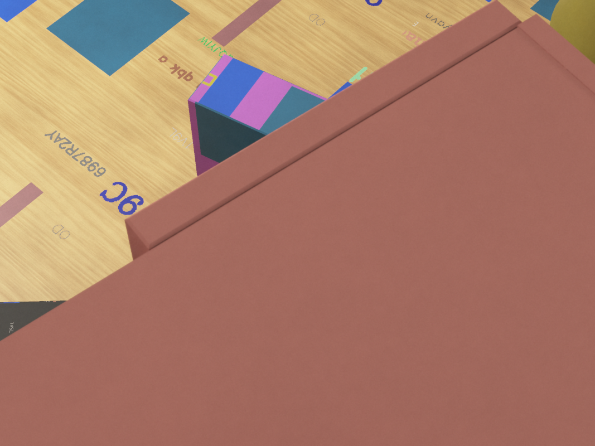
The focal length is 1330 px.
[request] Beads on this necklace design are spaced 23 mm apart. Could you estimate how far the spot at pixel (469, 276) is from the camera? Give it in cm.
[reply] Approximately 40.3 centimetres.
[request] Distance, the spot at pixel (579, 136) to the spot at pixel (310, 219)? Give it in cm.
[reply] Approximately 9.3 centimetres.
